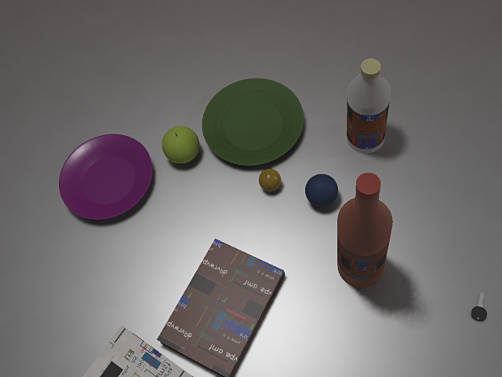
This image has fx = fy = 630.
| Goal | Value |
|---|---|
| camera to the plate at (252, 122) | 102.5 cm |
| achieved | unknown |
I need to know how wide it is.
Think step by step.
Depth ≈ 116.8 cm
Endpoints: (204, 137), (301, 105)
Apparent size = √((301 − 204)² + (137 − 105)²) = 102 px
True size = depth × apparent size / focal length = 116.8 × 102 / 630 = 18.9 cm
